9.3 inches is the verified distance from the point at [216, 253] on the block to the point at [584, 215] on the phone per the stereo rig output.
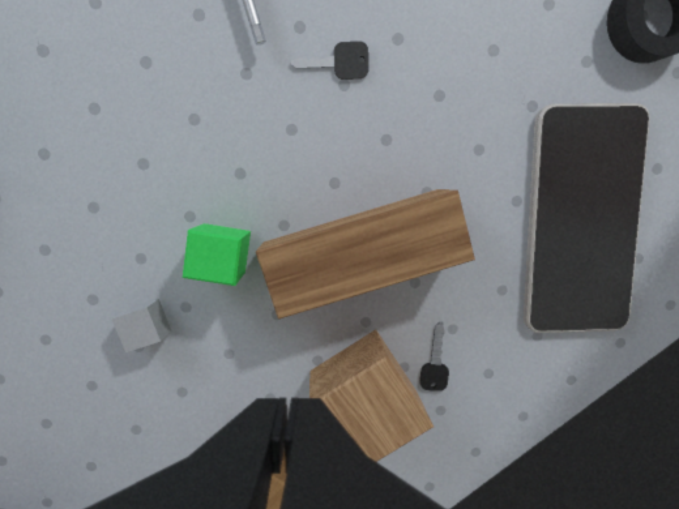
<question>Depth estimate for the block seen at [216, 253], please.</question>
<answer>around 10.7 inches</answer>
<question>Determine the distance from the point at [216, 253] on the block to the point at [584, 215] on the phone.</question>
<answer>9.3 inches</answer>
